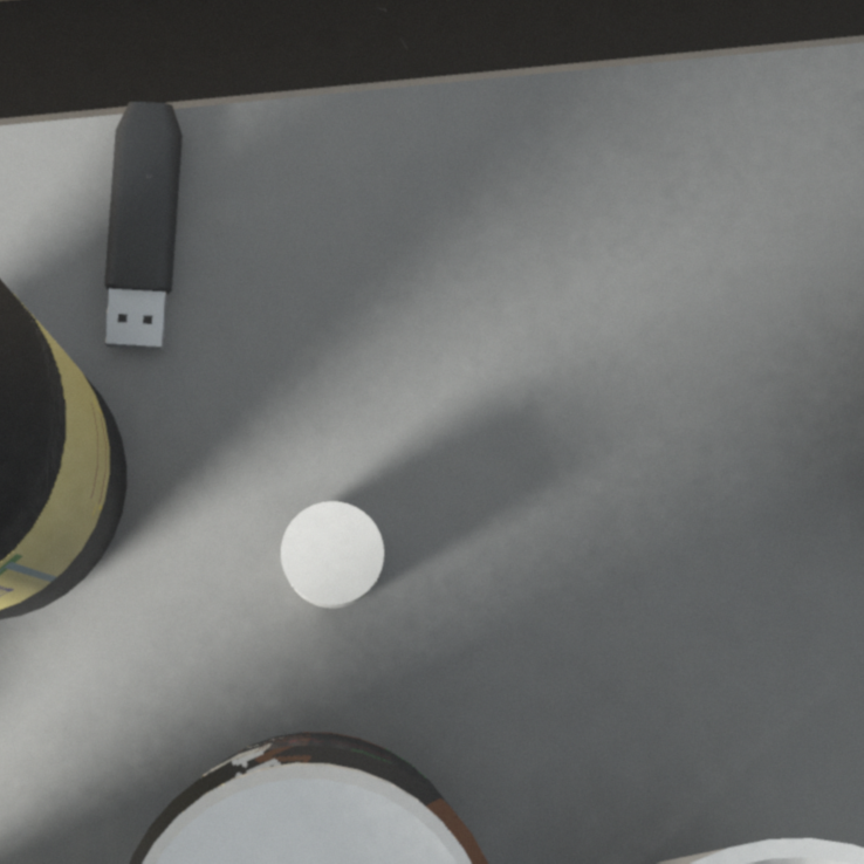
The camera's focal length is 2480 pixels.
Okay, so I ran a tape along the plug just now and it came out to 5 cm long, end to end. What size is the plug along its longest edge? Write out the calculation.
True span: about 5.0 cm, as given
There's nothing to calculate: the length is 5.0 cm.
